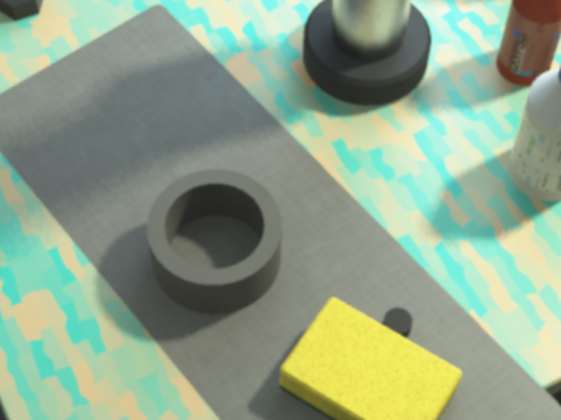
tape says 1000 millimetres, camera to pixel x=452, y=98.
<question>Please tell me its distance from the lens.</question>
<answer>1000 millimetres</answer>
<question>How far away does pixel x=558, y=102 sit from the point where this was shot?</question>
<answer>863 millimetres</answer>
